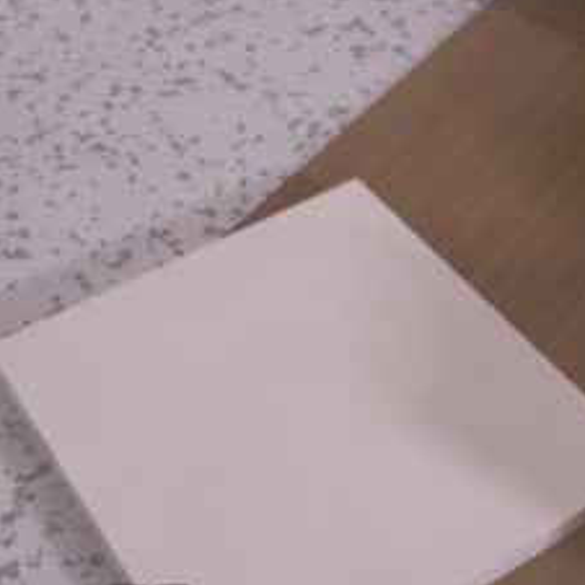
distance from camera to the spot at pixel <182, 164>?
244 mm

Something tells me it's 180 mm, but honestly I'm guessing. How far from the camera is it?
244 mm

